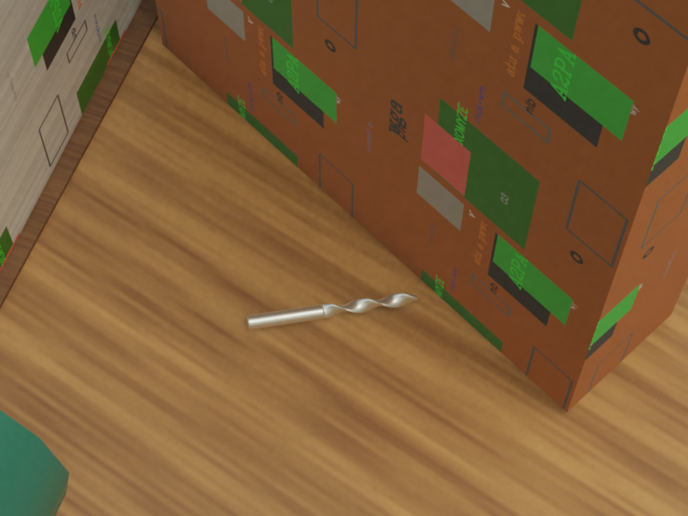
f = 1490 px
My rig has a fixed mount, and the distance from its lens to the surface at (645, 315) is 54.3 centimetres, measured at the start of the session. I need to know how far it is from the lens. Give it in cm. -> 54.3 centimetres
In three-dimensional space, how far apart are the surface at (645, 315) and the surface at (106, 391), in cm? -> 20.2 centimetres
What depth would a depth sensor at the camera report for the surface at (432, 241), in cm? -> 55.5 centimetres
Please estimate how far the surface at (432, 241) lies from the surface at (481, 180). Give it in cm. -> 6.6 centimetres
